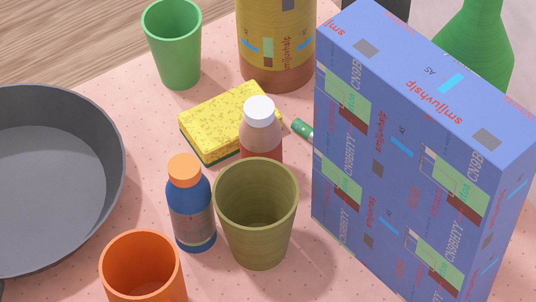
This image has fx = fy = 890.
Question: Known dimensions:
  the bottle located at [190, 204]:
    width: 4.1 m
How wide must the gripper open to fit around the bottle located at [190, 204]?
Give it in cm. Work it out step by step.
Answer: 4.1 m can't be right, so I'll go by the picture.
Depth ≈ 82.7 cm
Edges: (168, 207), (211, 198)
Size in the image = √((211 − 168)² + (207 − 198)²) = 44 px
Actual size = depth × size in the image ÷ focal length = 82.7 × 44 ÷ 890 = 4.1 cm
